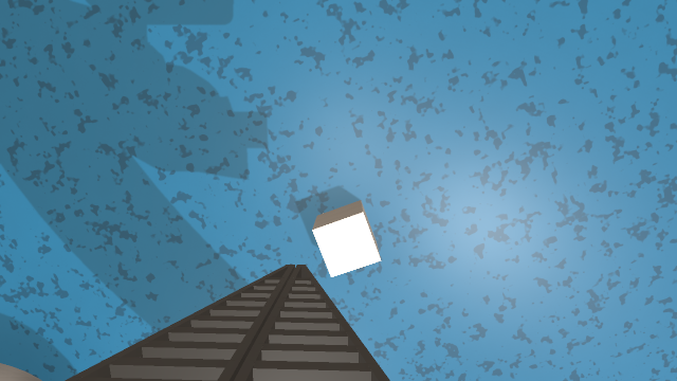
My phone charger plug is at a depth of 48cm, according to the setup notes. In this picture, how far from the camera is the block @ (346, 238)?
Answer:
17.5cm
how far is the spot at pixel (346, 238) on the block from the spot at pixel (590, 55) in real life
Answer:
17.2cm
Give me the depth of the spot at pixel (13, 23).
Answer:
18.7cm
